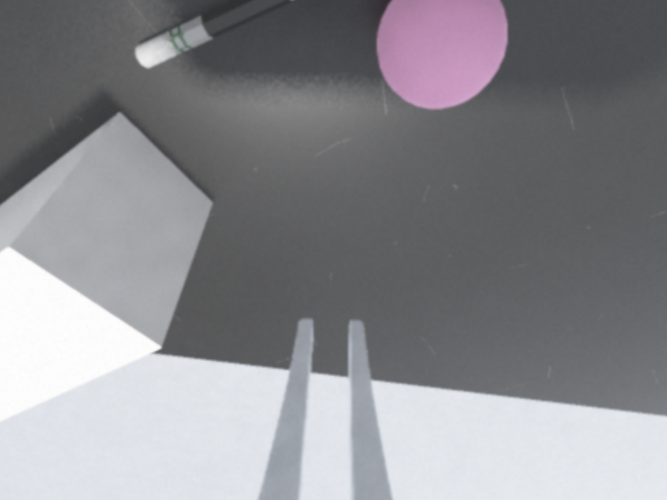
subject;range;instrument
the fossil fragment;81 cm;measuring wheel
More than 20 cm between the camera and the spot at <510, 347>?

Yes.

